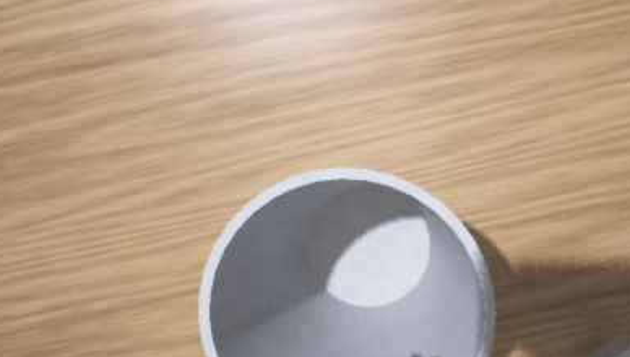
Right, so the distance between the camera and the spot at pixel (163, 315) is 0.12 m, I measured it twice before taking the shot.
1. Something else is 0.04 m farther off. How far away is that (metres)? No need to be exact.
0.16 m
